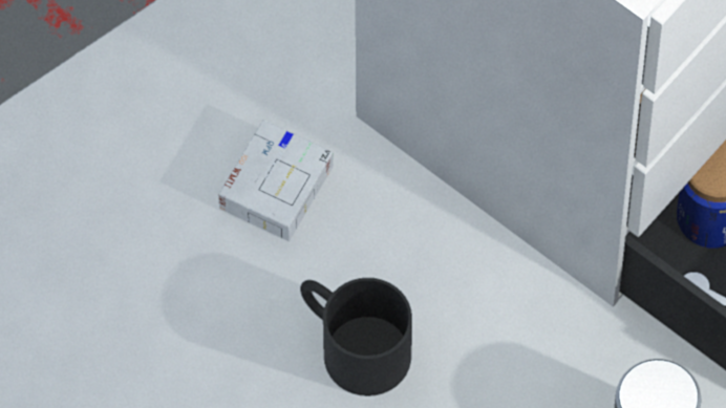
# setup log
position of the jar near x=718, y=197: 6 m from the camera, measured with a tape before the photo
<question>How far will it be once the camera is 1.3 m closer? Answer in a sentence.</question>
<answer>It works out to 4.7 m.</answer>
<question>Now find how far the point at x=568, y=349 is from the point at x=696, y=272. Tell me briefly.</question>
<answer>0.2 m</answer>
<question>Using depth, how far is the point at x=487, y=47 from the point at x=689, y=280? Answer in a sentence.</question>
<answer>It comes to 0.4 m.</answer>
